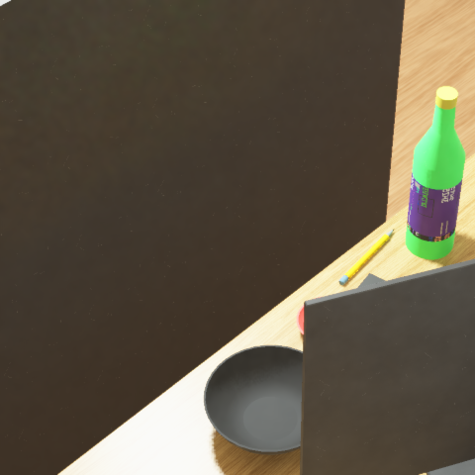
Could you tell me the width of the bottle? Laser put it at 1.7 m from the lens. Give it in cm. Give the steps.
Distance ≈ 170.0 cm, as given
Opposite edges: (412, 169), (462, 176)
Size in the image = √((462 − 412)² + (176 − 169)²) = 50 px
Focal length ≈ 1320 px
Physical size = distance × size in the image / focal length = 170.0 × 50 / 1320 = 6.4 cm
